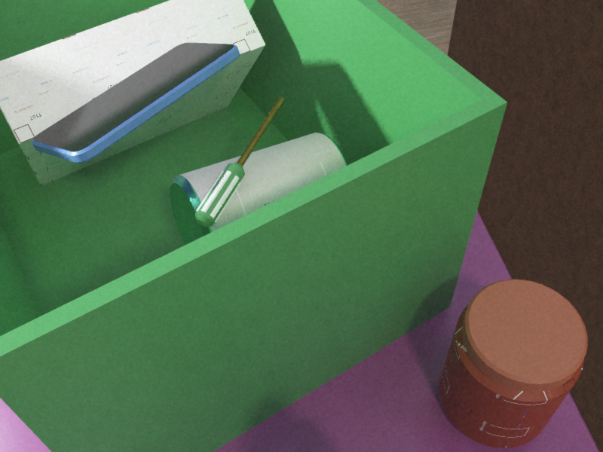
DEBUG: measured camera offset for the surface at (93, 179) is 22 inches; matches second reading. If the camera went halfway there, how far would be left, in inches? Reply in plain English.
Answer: It works out to 11 inches.
